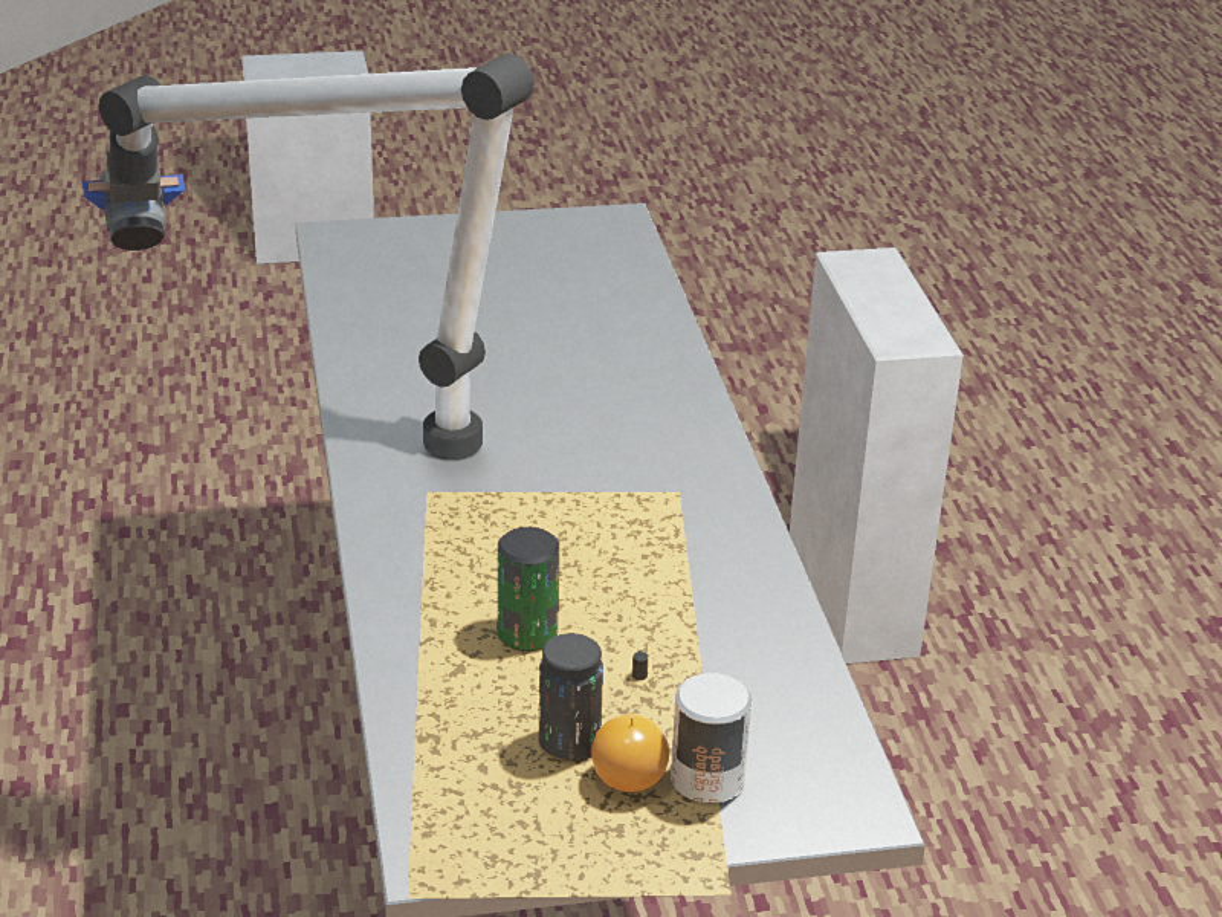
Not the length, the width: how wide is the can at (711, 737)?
0.07 m

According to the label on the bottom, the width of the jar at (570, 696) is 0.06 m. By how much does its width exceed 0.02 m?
0.04 m

